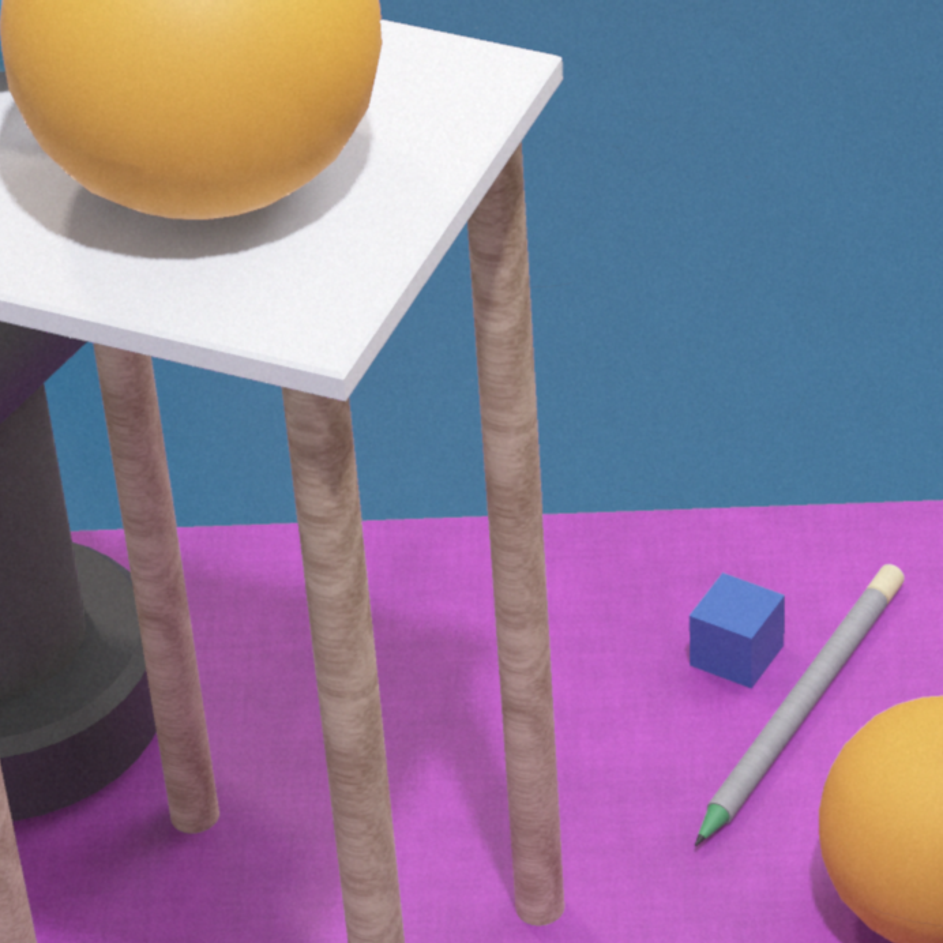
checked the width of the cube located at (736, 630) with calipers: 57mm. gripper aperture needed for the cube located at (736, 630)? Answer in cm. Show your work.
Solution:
Actual size = 5.7 cm (from the question)
Answer: 5.7 cm
